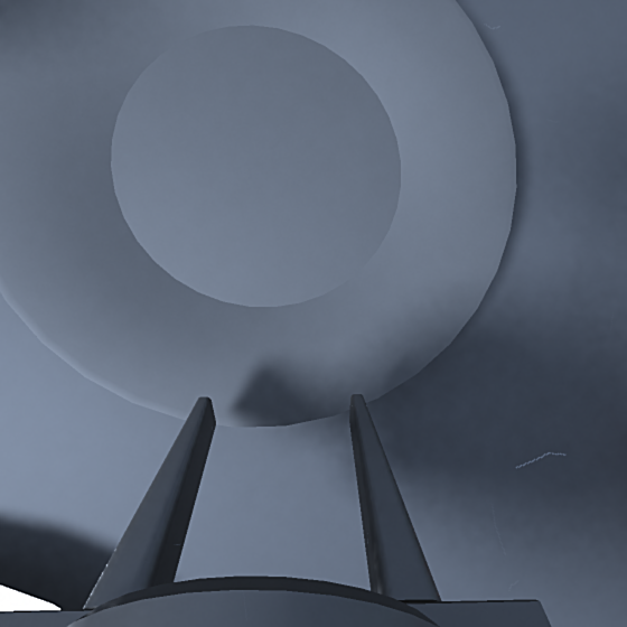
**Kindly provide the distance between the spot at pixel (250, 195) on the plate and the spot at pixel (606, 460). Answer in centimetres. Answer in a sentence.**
My estimate is 20cm.

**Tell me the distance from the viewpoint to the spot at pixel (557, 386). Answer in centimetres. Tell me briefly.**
17cm, roughly.

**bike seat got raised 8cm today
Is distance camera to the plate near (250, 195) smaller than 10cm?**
No

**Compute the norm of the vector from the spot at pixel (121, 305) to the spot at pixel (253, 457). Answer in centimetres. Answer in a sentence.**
I'd say 8cm.

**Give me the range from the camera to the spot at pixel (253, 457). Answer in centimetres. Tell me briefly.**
Close to 15cm.

